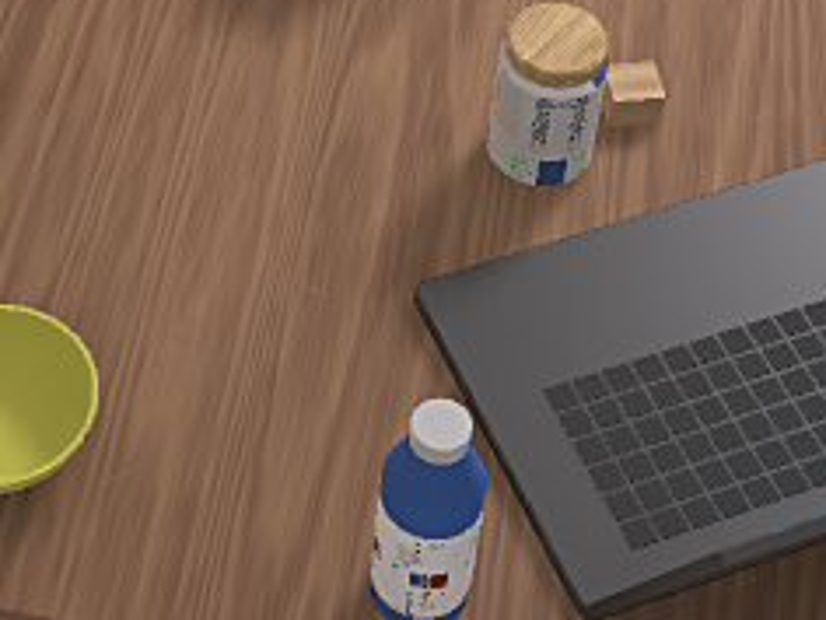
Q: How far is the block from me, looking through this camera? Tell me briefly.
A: The distance between the lens and the block is 1.4 meters.
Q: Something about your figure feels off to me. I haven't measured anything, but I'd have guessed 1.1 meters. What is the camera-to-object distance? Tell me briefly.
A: The z-distance from the camera to the block is 1.4 meters.
